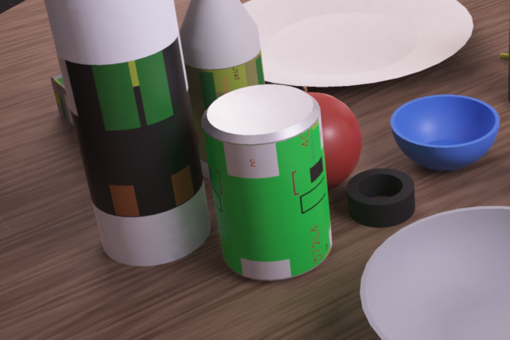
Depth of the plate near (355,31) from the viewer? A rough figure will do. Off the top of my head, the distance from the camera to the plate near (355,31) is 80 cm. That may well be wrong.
Around 95 cm.

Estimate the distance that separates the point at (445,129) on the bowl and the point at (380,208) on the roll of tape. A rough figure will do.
Around 13 cm.

